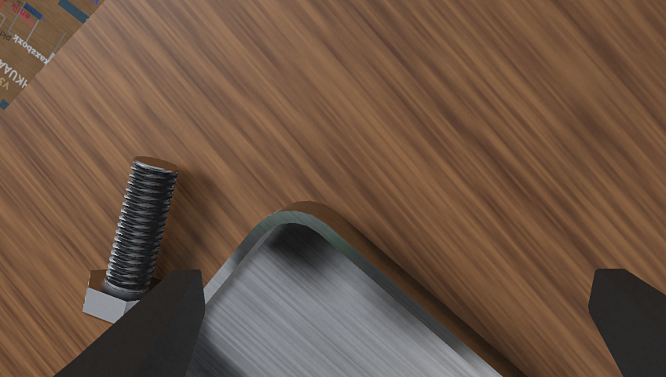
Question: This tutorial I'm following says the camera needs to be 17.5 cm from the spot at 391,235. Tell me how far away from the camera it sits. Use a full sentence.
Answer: The spot at 391,235 has a depth from the camera of 14.4 cm.

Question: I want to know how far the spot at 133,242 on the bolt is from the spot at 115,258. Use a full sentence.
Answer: Taking depth into account, the spot at 133,242 on the bolt and the spot at 115,258 are 0.7 cm apart.

